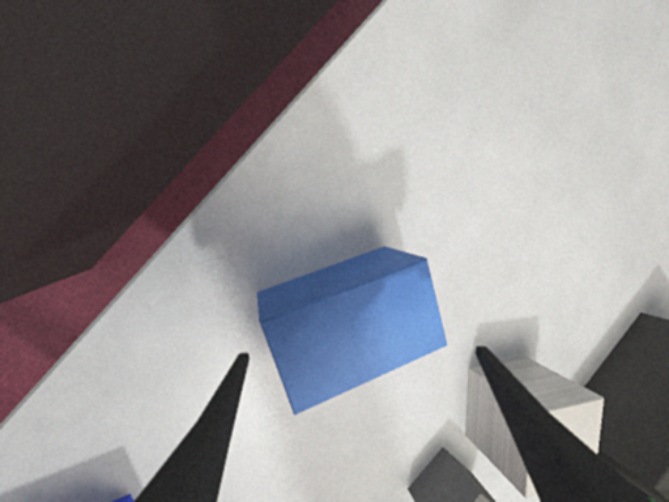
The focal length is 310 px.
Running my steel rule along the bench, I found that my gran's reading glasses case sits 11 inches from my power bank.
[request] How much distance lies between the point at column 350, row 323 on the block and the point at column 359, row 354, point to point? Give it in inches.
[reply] 0.6 inches.
